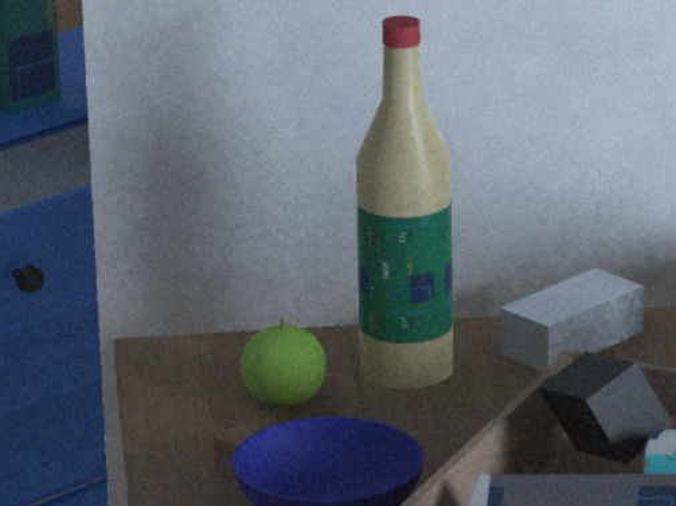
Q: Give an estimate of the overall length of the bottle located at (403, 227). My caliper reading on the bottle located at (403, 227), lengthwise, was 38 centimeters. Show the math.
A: Real span = 38.0 cm (given)
There's nothing to calculate: the length is 38.0 cm.
